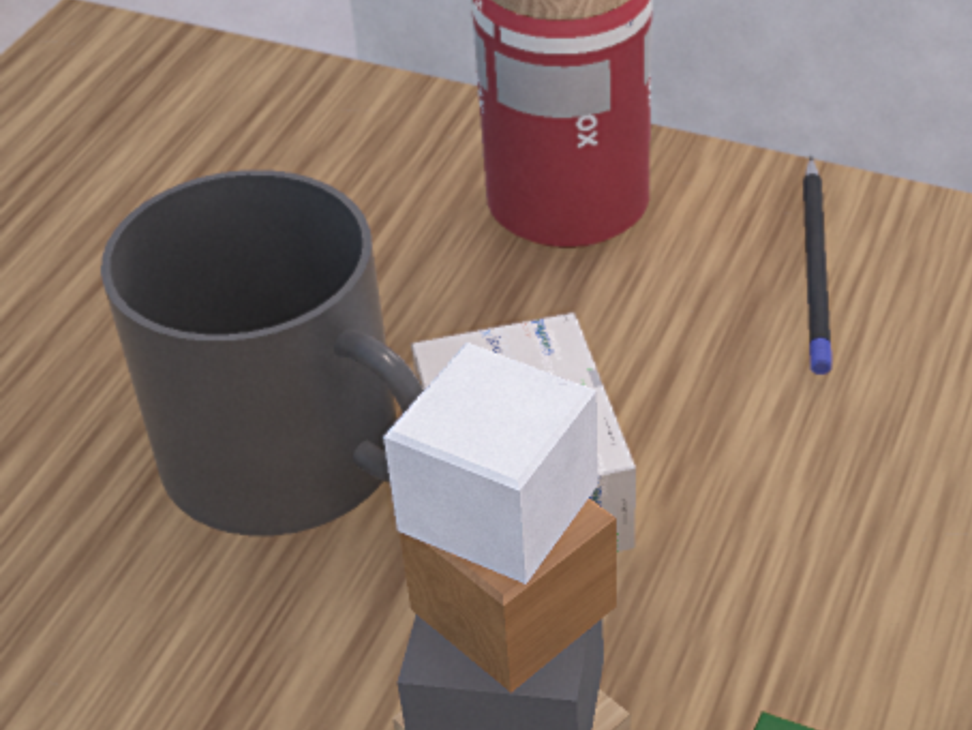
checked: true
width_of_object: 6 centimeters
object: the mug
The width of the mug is 6 centimeters.
